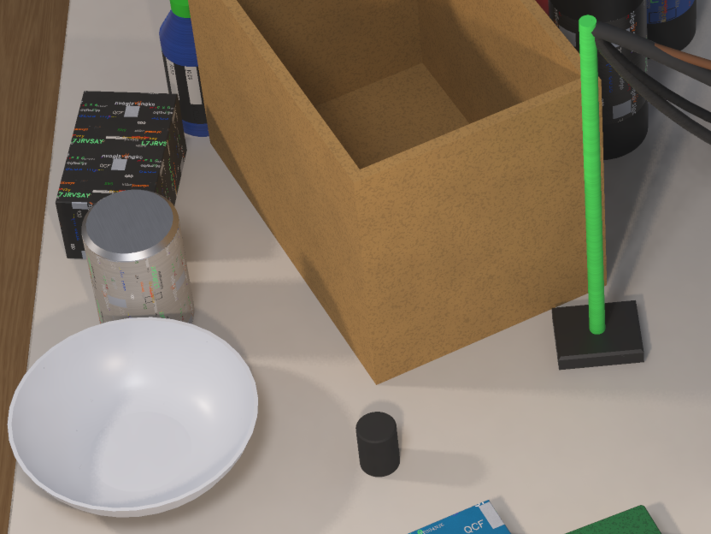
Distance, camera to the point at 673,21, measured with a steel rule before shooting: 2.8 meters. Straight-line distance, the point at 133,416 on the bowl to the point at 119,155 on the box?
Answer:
~0.24 meters
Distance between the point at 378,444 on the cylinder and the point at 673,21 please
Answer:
~0.53 meters
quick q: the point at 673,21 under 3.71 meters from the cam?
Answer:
yes
